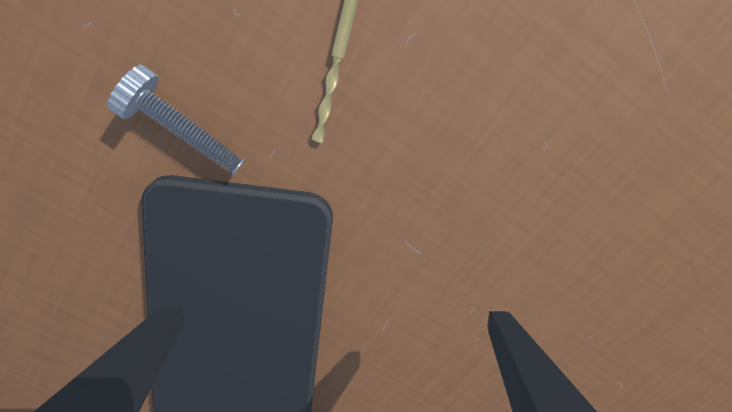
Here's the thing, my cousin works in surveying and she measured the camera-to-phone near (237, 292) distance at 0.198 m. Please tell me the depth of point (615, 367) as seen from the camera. 0.223 m.
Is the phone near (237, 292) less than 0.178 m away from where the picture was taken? No.
